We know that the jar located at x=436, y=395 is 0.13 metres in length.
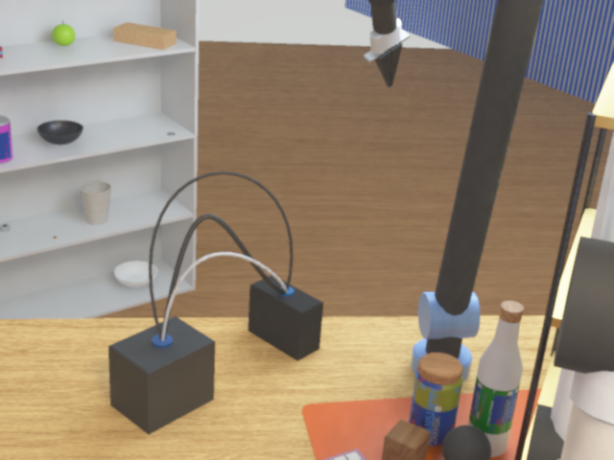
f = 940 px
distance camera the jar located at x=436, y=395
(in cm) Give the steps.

True span = 13.0 cm (as stated)
Edges: (429, 446), (442, 353)
Apparent span = √((442 − 429)² + (446 − 353)²) = 94 px
Distance = focal length × true span ÷ apparent span = 940 × 13.0 ÷ 94 = 130.0 cm
